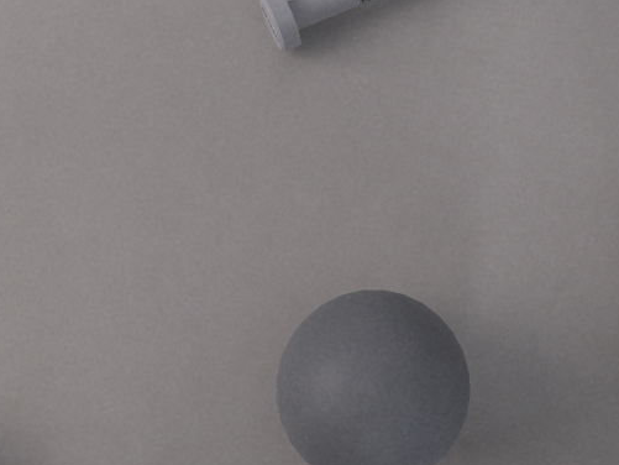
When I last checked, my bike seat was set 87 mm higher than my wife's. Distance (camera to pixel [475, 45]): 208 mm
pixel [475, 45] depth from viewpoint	208 mm
